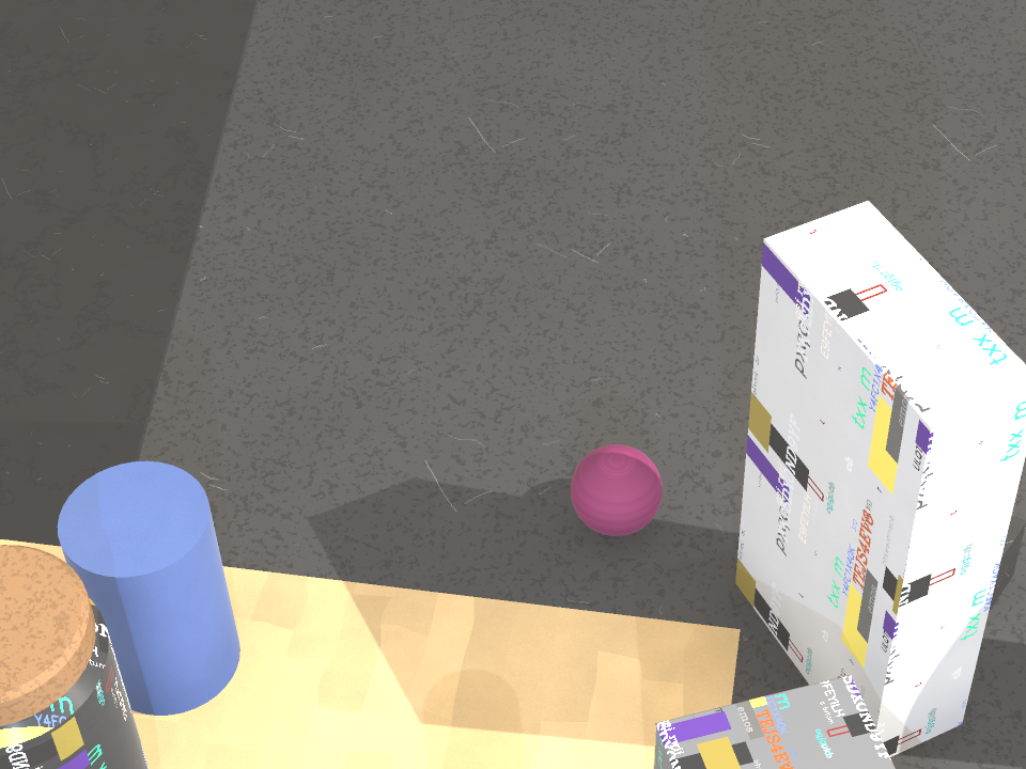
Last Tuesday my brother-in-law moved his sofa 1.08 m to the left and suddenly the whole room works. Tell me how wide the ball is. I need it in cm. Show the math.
Distance from the camera ≈ 77.2 cm
Opposite edges: (571, 490), (662, 490)
Size in pixels = 662 - 571 = 91 px
Focal length ≈ 1960 px
True size = distance from the camera * size in pixels / focal length = 77.2 * 91 / 1960 = 3.6 cm
